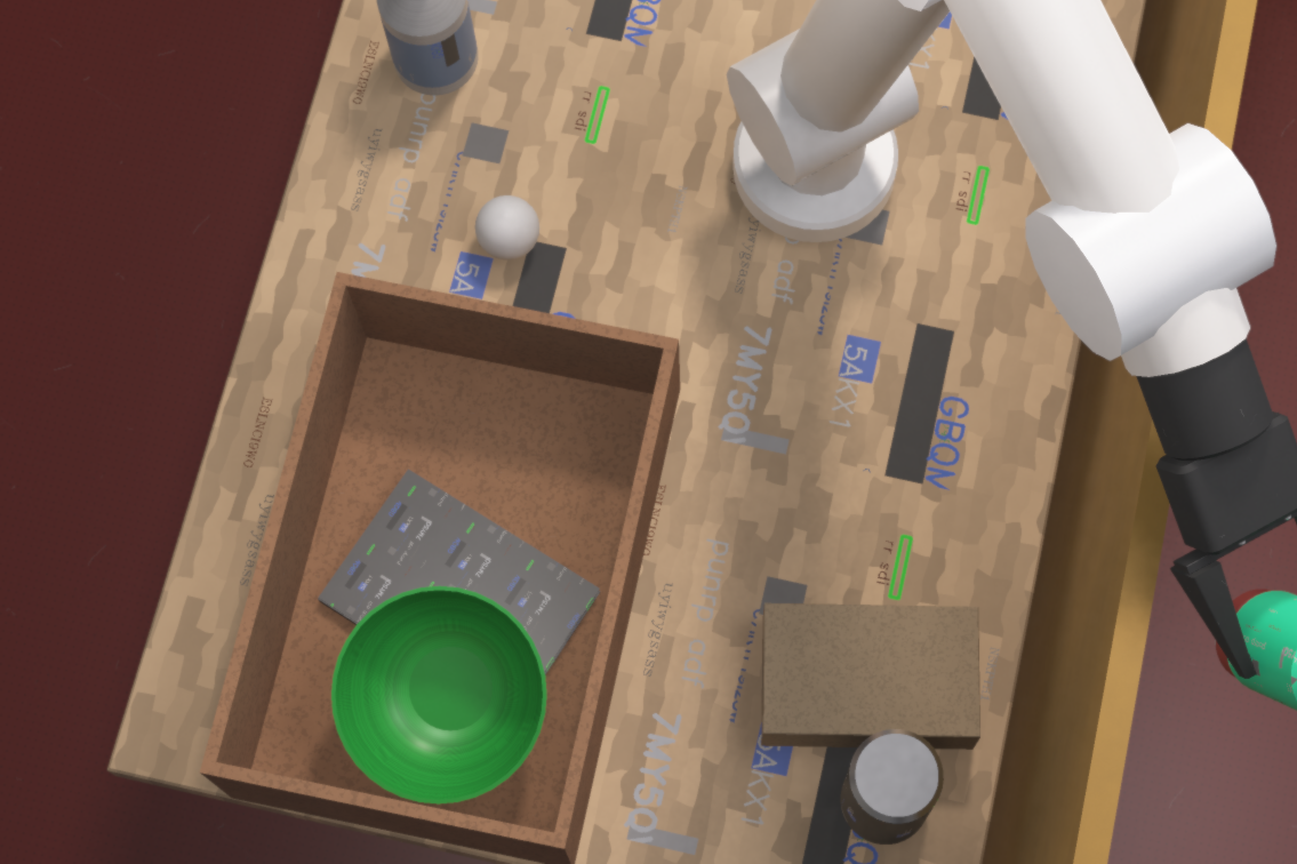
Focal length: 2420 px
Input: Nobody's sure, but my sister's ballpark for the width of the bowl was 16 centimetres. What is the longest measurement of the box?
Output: 16 centimetres.
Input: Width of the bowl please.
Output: 15 centimetres.
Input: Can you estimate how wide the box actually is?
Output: 10 centimetres.
